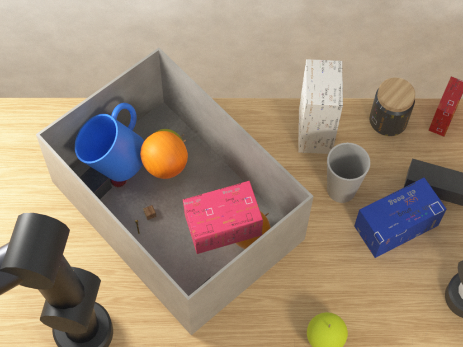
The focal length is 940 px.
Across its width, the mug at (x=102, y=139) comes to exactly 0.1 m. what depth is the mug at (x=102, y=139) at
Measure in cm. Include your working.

Real span = 10.0 cm, as given
Edge pixels: (82, 161), (138, 134)
Span in pixels = sqrt((138 - 82)**2 + (161 - 134)**2) = 62 px
Distance from the camera = focal length * real span / span in pixels = 940 * 10.0 / 62 = 151.6 cm
